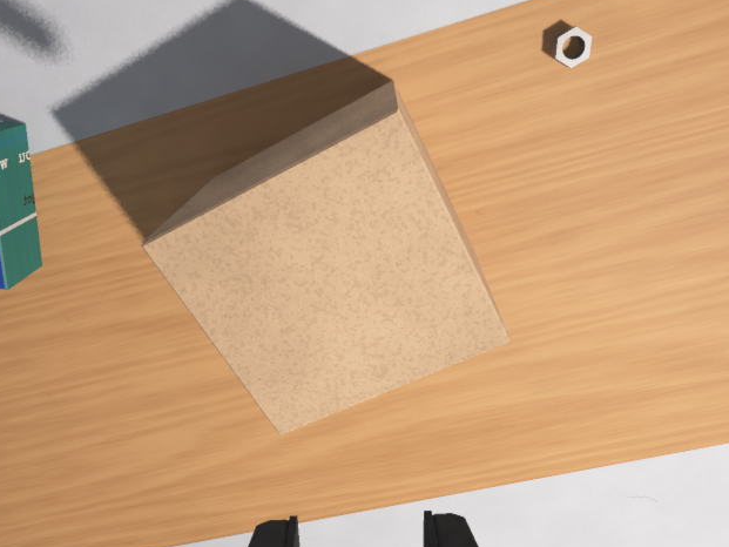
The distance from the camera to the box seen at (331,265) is 169 mm.
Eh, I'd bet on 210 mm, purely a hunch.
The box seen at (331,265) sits 169 mm from the camera.
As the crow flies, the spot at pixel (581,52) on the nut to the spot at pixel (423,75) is 62 mm.
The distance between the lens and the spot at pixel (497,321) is 175 mm.
